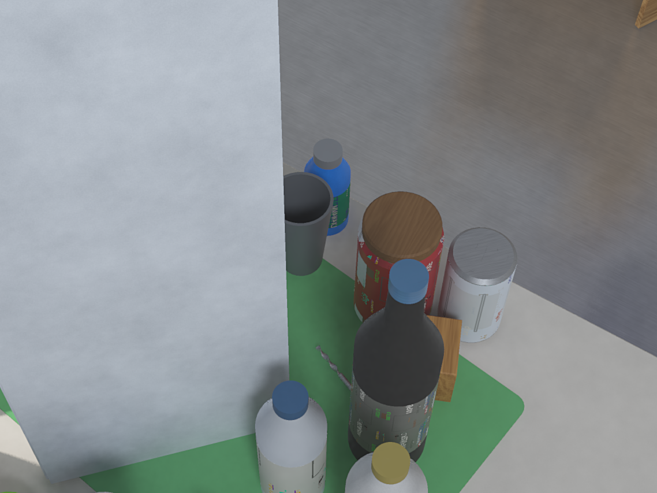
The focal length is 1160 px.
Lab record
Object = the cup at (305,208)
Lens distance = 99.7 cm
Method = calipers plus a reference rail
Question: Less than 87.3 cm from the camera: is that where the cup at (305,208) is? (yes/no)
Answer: no

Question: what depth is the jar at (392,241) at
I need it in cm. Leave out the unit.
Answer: 88.6

